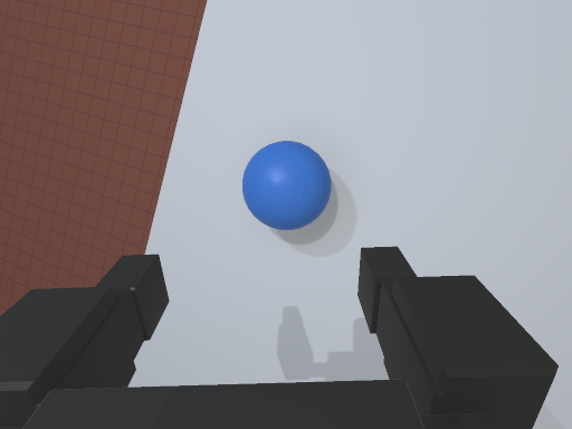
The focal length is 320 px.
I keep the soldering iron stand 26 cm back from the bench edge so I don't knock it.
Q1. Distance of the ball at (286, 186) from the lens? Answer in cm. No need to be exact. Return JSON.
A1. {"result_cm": 21}

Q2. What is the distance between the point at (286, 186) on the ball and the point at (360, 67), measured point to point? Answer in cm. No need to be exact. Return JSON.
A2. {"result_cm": 12}

